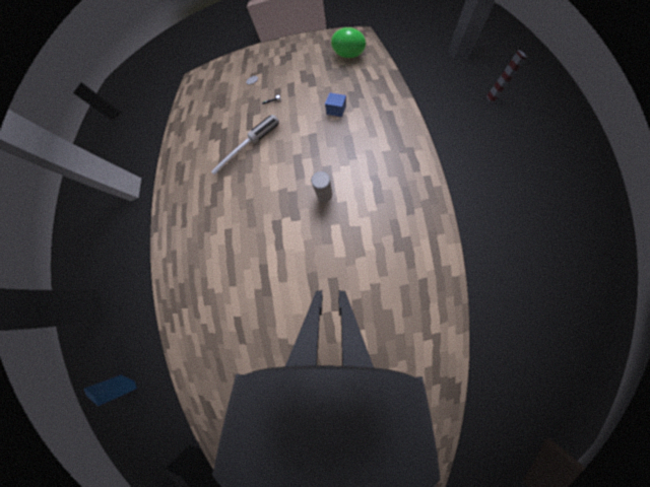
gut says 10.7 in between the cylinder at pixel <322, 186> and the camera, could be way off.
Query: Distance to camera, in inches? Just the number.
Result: 8.9
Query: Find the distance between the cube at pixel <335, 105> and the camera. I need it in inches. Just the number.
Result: 10.5
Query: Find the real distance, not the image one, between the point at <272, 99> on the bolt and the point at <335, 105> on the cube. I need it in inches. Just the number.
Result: 4.6
